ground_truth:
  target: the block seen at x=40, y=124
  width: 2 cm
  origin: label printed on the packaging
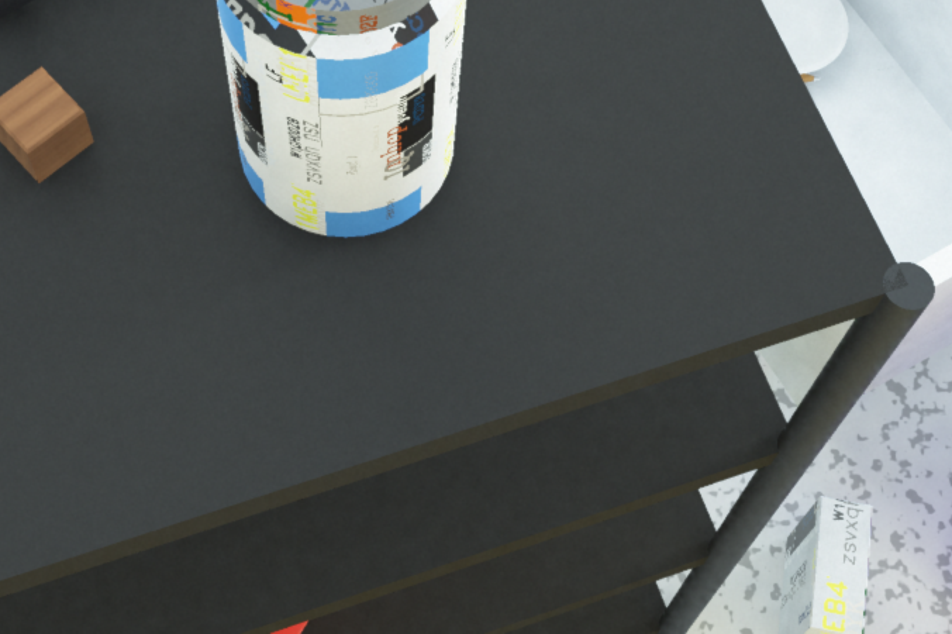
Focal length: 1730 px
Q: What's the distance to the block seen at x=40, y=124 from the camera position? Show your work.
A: Real size: about 2.0 cm, as given
Opposite edges: (7, 148), (72, 99)
Size in pixels = sqrt((72 - 7)^2 + (148 - 99)^2) = 81 px
Depth = focal length * real size / size in pixels = 1730 * 2.0 / 81 = 42.7 cm
